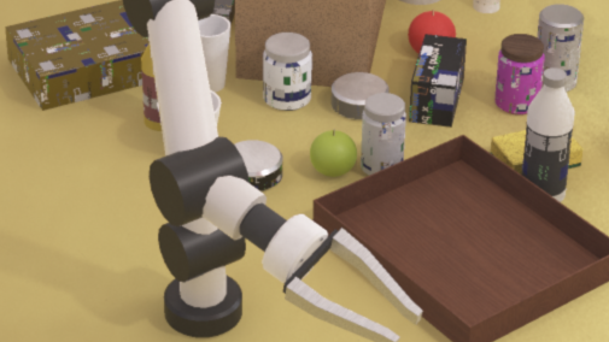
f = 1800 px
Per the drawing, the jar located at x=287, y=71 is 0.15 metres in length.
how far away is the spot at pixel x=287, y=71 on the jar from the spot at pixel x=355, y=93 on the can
approx. 0.14 metres
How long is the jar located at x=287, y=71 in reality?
0.15 metres
